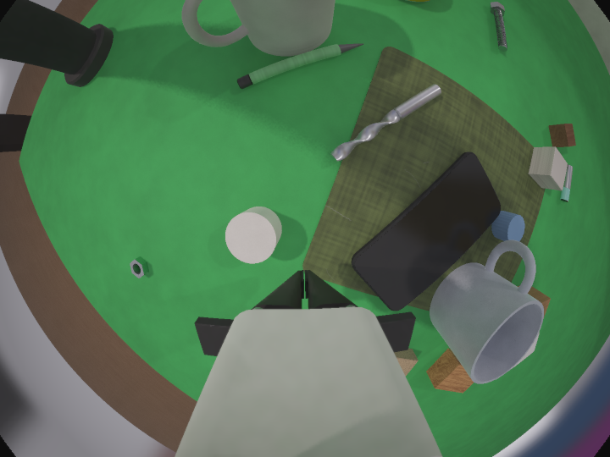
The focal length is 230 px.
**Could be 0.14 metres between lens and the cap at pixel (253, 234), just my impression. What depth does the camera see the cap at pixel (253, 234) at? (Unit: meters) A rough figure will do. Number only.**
0.16

